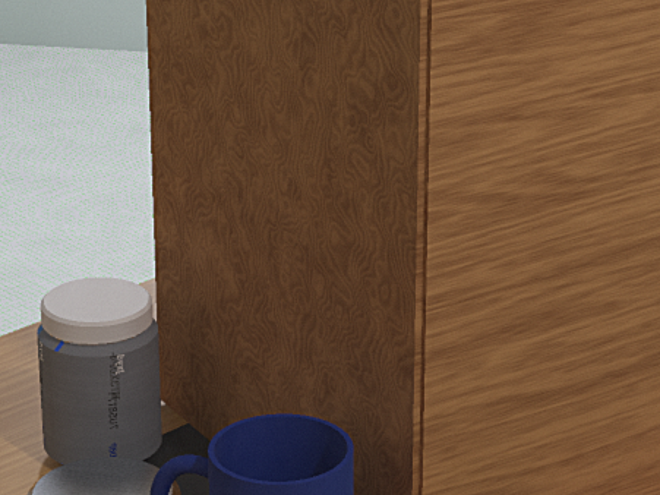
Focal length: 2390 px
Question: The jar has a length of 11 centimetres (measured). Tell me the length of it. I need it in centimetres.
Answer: 11

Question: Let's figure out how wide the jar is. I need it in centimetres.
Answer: 7

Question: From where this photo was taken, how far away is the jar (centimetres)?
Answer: 143

